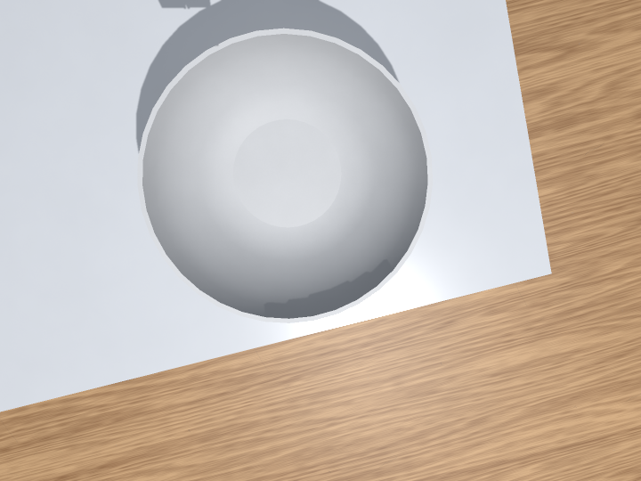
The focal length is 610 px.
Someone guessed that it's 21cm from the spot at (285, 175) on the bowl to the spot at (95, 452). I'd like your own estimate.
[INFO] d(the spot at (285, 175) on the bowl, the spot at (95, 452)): 25.5cm
